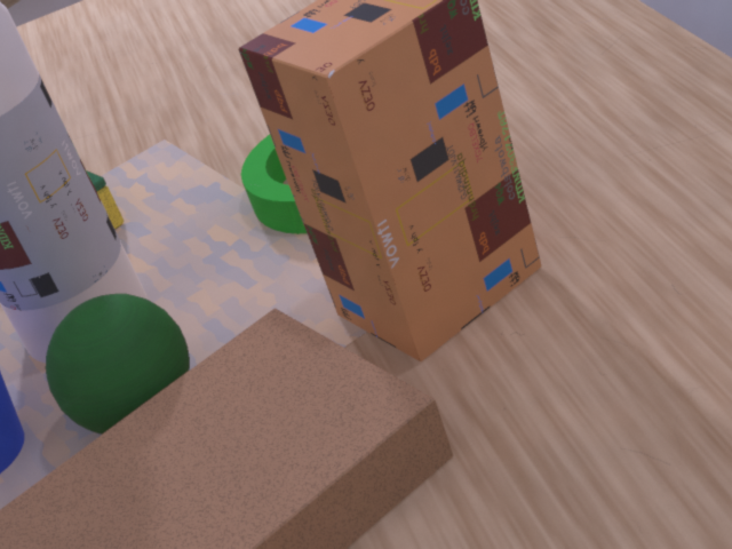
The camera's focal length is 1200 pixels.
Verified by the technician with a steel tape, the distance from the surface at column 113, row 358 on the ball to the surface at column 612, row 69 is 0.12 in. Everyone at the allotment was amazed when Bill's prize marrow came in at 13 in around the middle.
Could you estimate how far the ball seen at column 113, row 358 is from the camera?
about 22 in
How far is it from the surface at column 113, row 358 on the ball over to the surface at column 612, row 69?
About 15.1 in, going by the photo. Is 0.12 in a typo?
